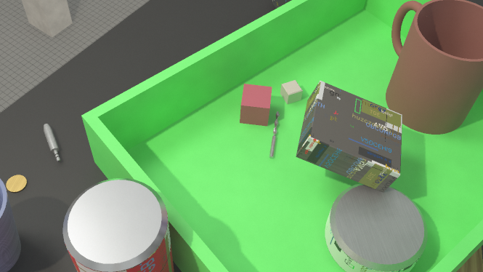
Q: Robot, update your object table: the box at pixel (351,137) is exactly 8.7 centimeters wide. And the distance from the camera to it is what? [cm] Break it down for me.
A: Real span = 8.7 cm (from the question)
Edges: (304, 117), (400, 156)
Apparent span = √((400 − 304)² + (156 − 117)²) = 104 px
Focal length ≈ 560 px
Distance from the camera = focal length × real span ÷ apparent span = 560 × 8.7 ÷ 104 = 46.8 cm
